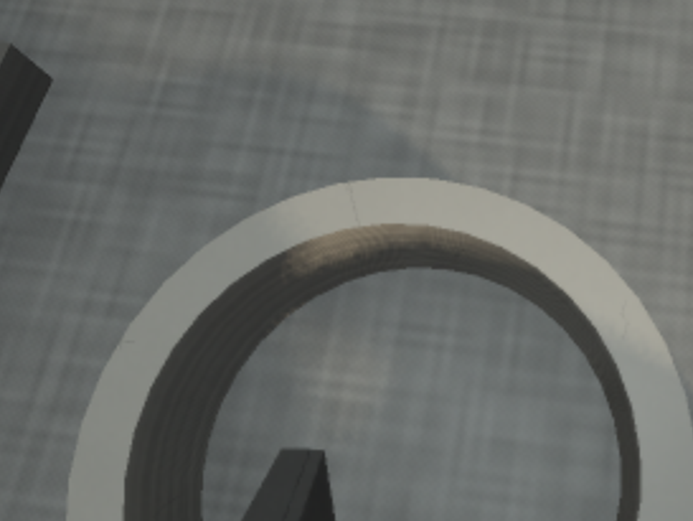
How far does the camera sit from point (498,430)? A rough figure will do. ~12 centimeters
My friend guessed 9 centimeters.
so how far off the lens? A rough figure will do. ~12 centimeters
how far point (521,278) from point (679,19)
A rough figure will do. ~7 centimeters
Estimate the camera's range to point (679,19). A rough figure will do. ~13 centimeters
